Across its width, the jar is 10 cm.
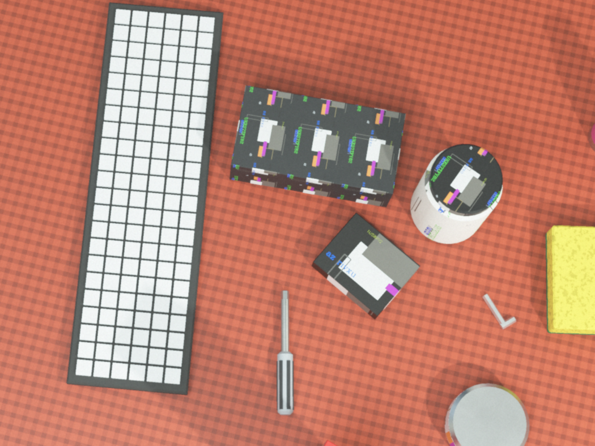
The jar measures 10 cm across.
